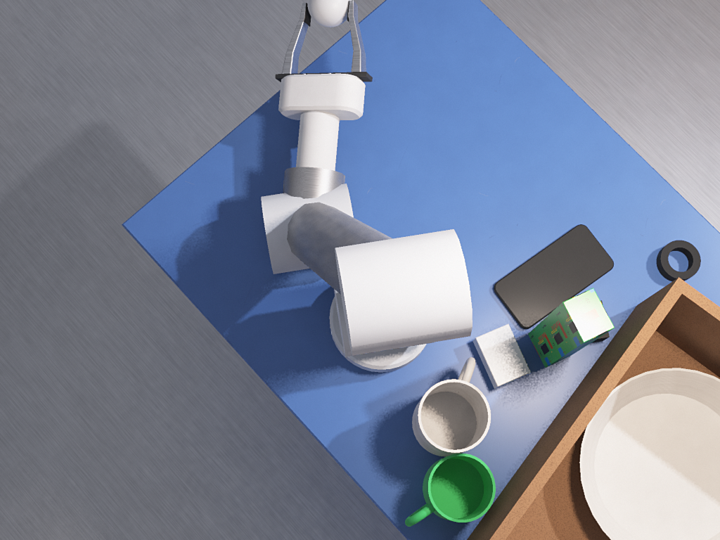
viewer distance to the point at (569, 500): 1254 mm
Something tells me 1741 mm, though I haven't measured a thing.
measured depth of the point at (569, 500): 1254 mm
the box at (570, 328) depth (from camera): 1106 mm
